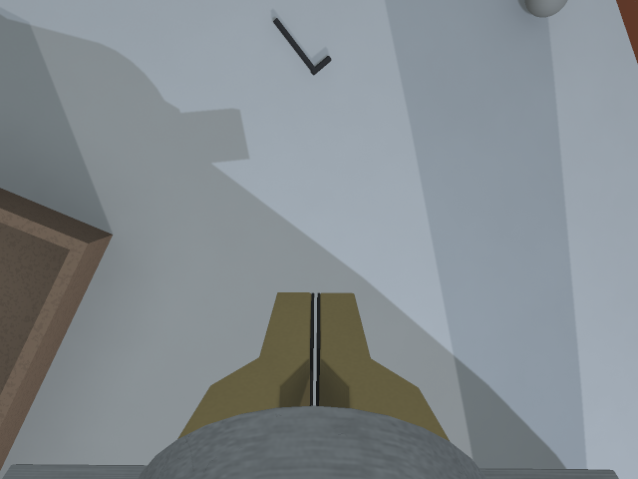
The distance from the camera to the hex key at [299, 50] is 0.22 meters.
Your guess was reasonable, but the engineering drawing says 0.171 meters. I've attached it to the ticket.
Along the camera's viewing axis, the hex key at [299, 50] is 0.171 meters out.
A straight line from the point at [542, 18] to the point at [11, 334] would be 0.254 meters long.
